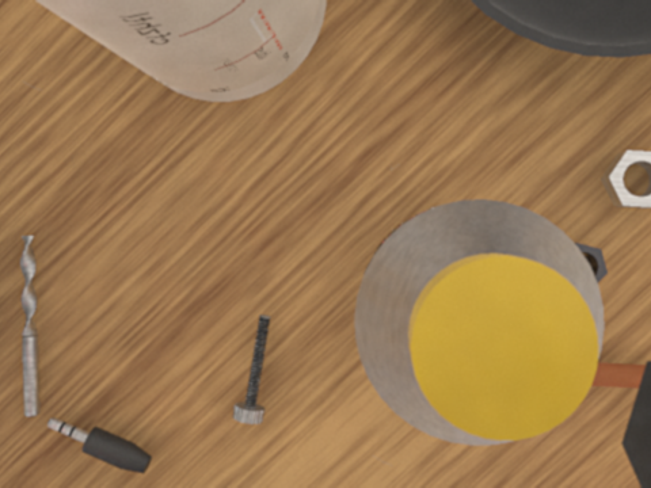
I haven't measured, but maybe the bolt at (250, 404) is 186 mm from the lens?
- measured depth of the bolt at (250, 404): 216 mm
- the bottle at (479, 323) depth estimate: 113 mm
